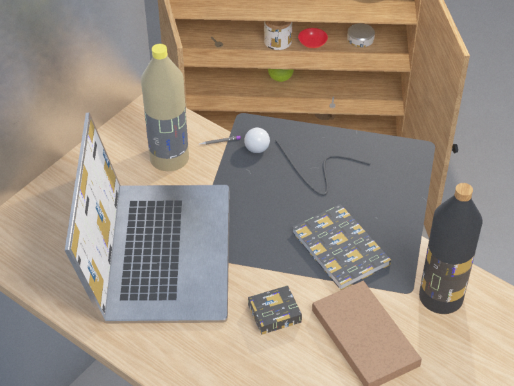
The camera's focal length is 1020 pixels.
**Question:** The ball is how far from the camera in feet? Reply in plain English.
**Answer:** It's 7.4 feet away.

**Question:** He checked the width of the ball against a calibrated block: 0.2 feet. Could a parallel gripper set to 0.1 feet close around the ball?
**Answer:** nope

